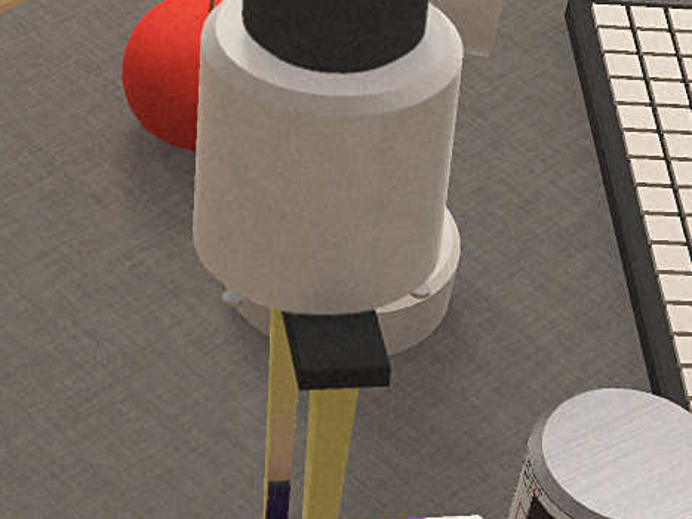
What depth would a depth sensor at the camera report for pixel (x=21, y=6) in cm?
126 centimetres

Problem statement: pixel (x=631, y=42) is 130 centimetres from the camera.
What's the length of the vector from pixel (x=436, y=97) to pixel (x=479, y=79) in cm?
70.3 centimetres

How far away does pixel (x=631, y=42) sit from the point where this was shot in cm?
130 centimetres

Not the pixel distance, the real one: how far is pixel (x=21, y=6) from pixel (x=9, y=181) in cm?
12.8 centimetres

